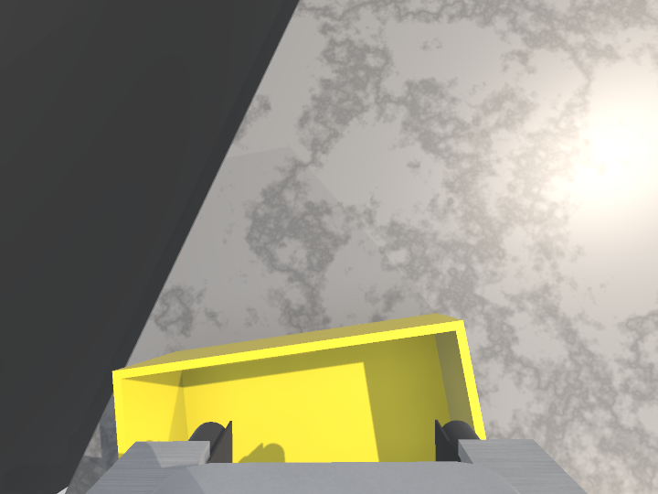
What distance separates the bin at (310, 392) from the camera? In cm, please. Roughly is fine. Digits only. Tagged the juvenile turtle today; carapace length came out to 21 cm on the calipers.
28
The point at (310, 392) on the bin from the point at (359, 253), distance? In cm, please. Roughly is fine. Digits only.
11
